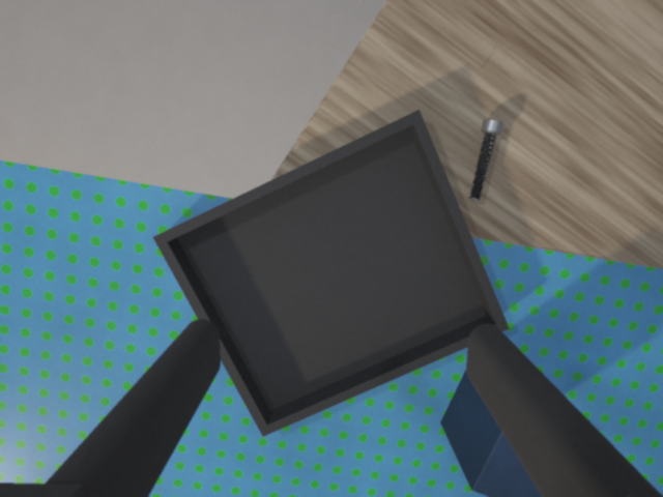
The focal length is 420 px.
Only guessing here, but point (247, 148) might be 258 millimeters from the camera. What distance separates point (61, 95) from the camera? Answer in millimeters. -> 856 mm
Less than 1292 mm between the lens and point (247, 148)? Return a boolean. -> True
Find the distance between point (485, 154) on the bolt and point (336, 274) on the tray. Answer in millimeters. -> 118 mm
